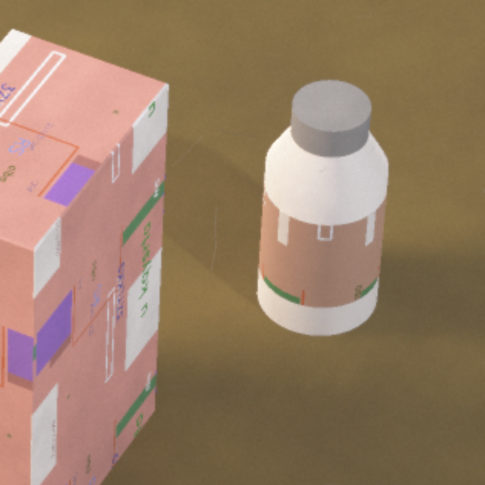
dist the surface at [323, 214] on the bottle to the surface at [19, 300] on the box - 19 centimeters
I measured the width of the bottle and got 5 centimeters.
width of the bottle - 5 centimeters
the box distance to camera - 159 centimeters
